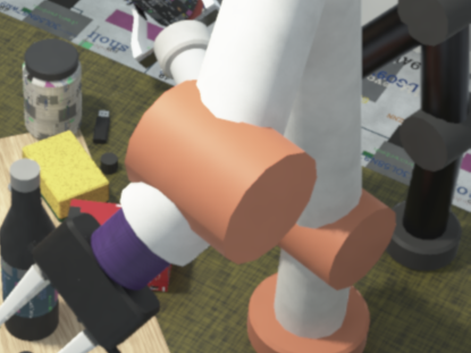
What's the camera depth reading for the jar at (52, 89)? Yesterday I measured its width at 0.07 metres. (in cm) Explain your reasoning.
Physical span = 7.0 cm (given)
Edge pixels: (24, 89), (81, 89)
Span in the image = 81 − 24 = 57 px
Focal length ≈ 1530 px
Depth = focal length × physical span ÷ span in the image = 1530 × 7.0 ÷ 57 = 187.9 cm
